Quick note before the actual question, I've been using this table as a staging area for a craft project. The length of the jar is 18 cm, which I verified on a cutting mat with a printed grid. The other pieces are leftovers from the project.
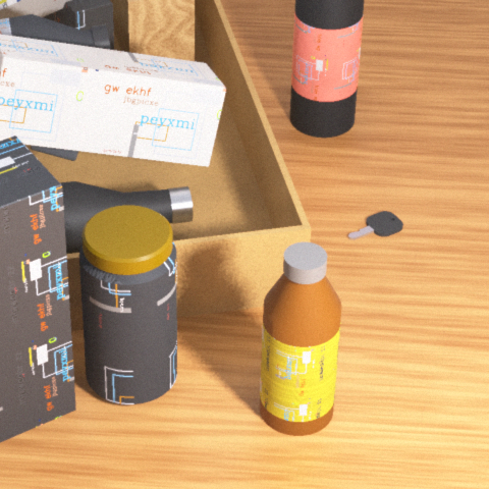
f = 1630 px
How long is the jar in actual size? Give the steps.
True span ≈ 18.0 cm (given)
No estimate is needed, so the answer is 18.0 cm.
